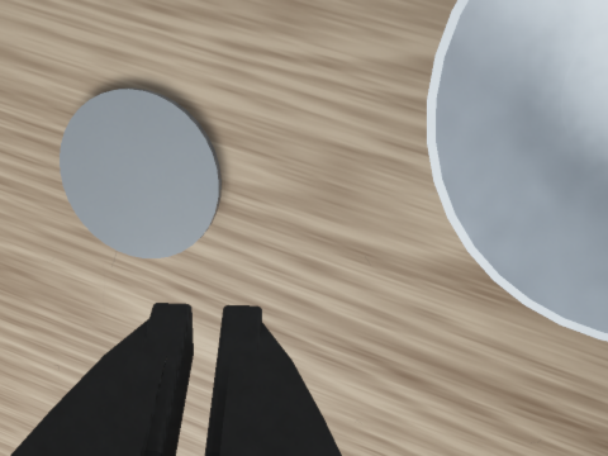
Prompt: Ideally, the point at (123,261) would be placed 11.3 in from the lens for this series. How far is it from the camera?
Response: Around 12.6 in

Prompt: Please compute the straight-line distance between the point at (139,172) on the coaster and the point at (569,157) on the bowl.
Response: Around 7.5 in

